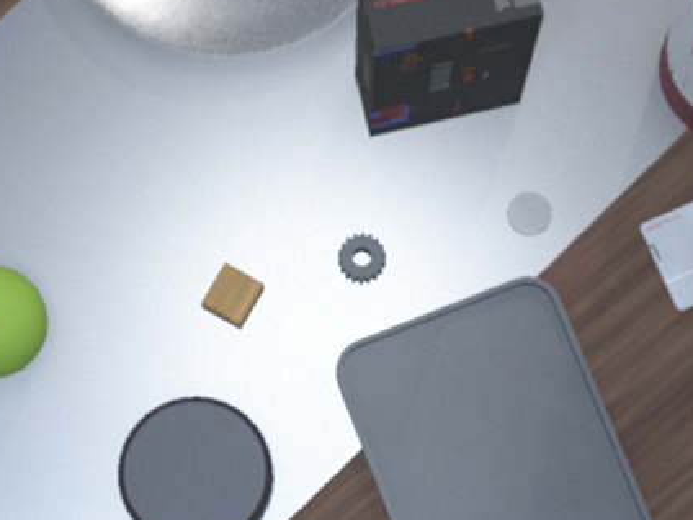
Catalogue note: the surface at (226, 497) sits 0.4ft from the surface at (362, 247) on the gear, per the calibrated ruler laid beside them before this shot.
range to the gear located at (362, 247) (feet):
3.7
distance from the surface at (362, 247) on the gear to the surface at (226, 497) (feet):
0.4
